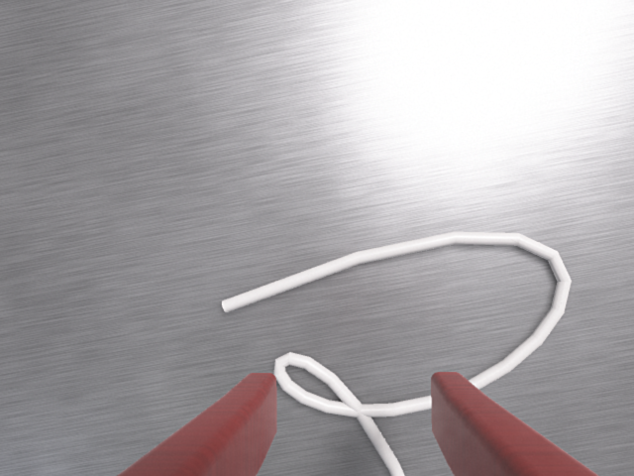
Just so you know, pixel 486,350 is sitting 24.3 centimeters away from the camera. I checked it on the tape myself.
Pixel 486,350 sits 24.3 centimeters from the camera.
